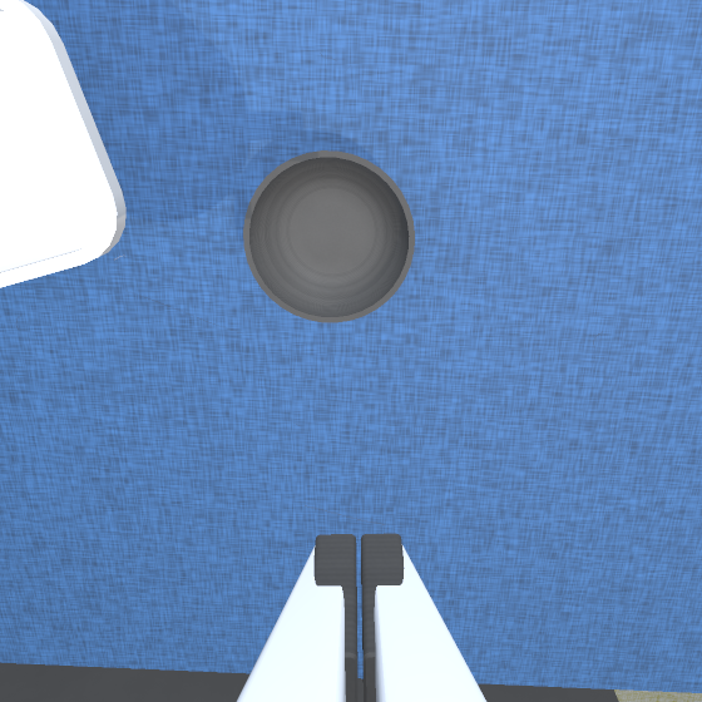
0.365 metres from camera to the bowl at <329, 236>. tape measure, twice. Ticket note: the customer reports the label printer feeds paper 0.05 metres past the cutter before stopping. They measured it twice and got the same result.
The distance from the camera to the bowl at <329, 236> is 0.365 metres.
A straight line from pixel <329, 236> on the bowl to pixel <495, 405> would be 0.159 metres long.
